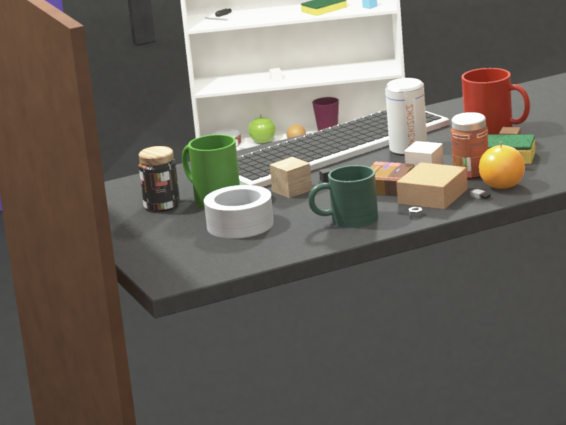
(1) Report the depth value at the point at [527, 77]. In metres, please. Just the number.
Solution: 5.62
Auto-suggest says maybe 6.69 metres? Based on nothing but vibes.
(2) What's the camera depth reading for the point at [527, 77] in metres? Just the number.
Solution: 5.62
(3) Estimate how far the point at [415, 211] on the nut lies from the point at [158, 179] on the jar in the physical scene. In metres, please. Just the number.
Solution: 0.43
